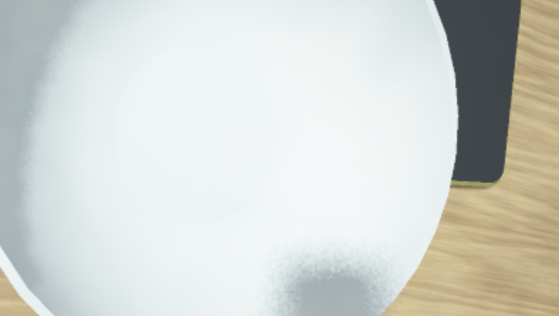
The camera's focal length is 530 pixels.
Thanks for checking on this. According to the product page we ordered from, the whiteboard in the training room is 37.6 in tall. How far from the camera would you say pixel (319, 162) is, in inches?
9.4 in
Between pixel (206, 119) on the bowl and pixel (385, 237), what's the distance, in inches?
3.4 in
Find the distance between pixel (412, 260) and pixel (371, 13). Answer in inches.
3.8 in
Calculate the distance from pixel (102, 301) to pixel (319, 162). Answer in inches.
4.4 in
